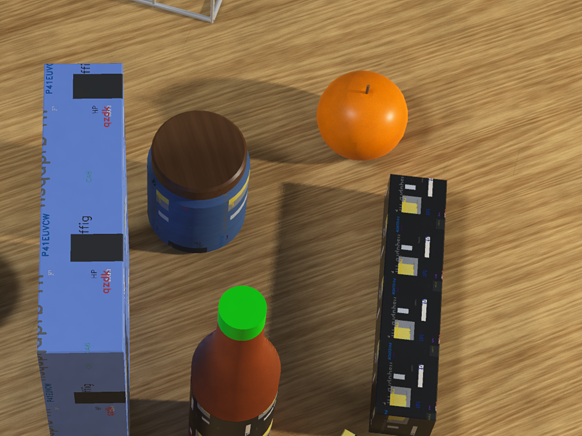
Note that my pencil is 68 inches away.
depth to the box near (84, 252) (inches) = 37.9
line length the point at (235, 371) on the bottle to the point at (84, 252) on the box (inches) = 5.5
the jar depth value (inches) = 46.6
